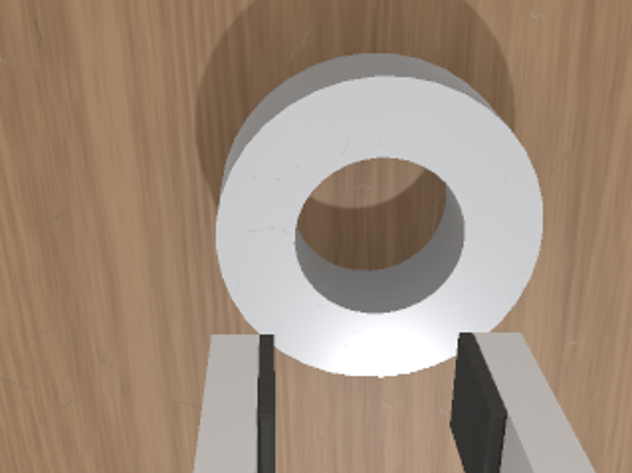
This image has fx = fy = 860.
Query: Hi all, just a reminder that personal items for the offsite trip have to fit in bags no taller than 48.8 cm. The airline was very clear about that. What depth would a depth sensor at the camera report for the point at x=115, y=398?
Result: 19.5 cm.
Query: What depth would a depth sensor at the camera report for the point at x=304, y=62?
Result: 16.6 cm.
